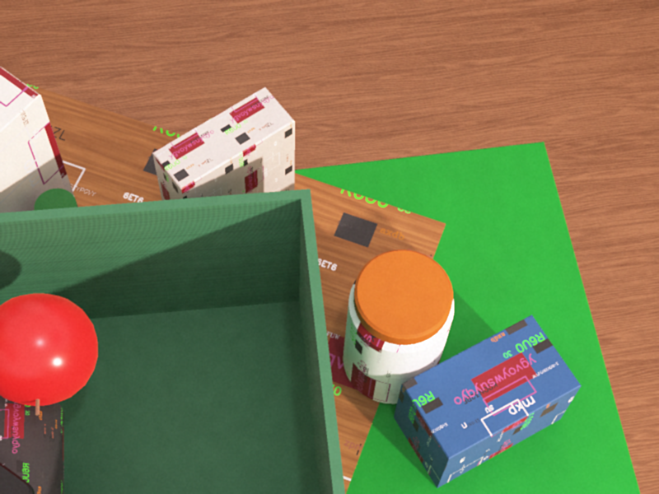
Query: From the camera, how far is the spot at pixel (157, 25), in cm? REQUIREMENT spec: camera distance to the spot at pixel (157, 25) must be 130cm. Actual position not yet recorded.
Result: 222.4cm
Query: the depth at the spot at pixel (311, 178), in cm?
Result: 100cm
